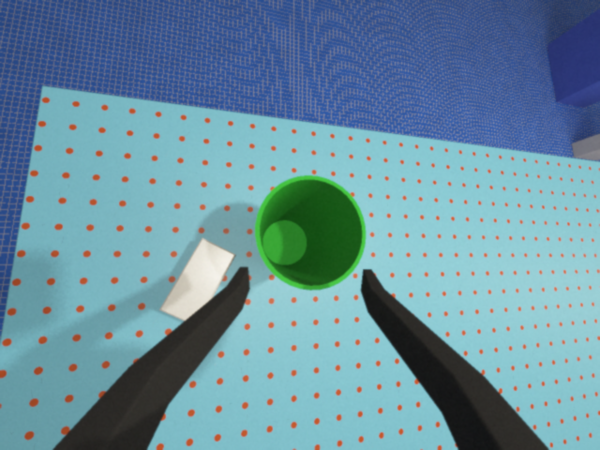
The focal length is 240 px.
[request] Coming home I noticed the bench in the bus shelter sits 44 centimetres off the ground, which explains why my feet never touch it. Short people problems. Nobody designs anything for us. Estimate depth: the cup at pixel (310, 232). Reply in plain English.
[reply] Around 26.3 centimetres.
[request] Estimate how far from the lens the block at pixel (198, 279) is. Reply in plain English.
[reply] I'd say 21.8 centimetres.
